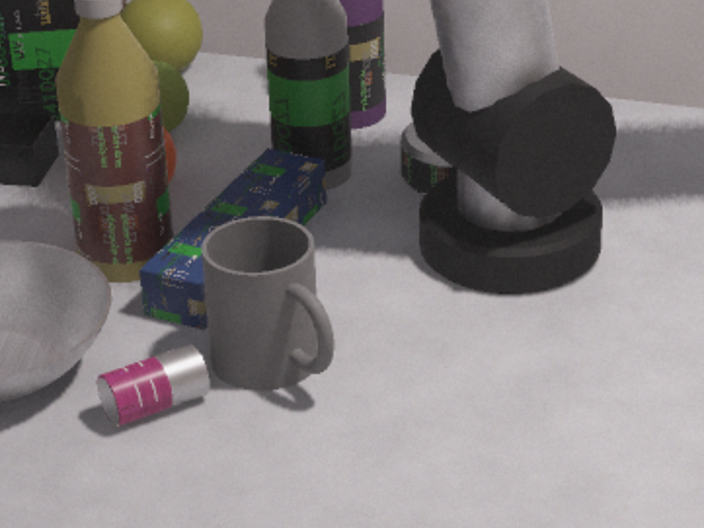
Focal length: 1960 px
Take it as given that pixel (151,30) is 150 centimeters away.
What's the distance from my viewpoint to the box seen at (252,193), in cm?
130.6 centimetres.

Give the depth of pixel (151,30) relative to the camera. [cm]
150 centimetres.

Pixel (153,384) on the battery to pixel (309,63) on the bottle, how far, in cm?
29 centimetres.

